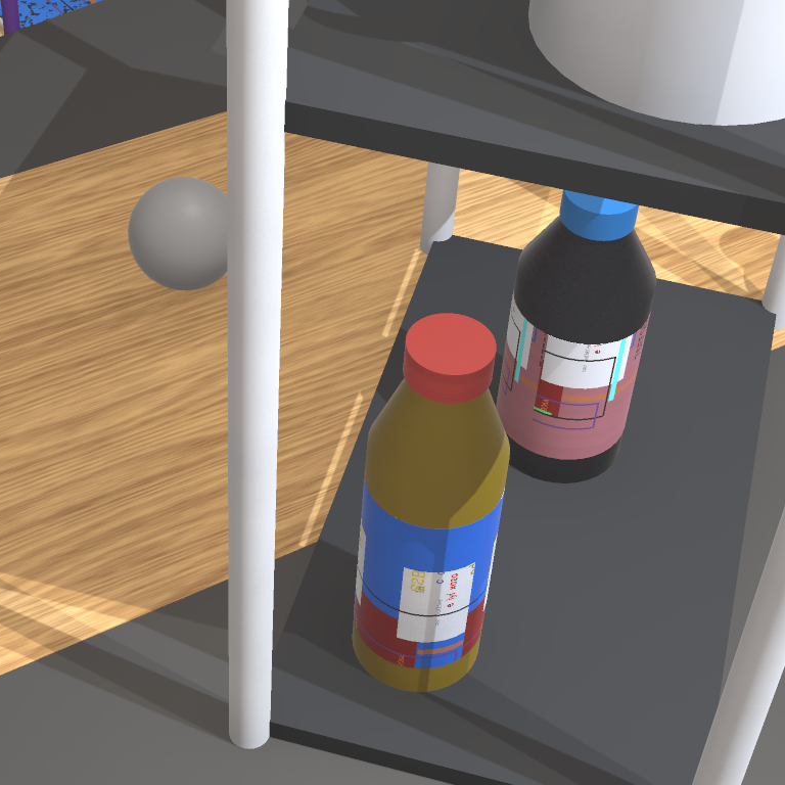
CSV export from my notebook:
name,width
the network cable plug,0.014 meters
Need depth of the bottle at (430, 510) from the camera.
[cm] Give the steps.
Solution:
Actual size ~ 4.9 cm
Endpoints: (363, 492), (500, 512)
Size in pixels = sqrt((500 - 363)**2 + (512 - 492)**2) = 138 px
Focal length ~ 1730 px
Depth = focal length * actual size / size in pixels = 1730 * 4.9 / 138 = 61.4 cm
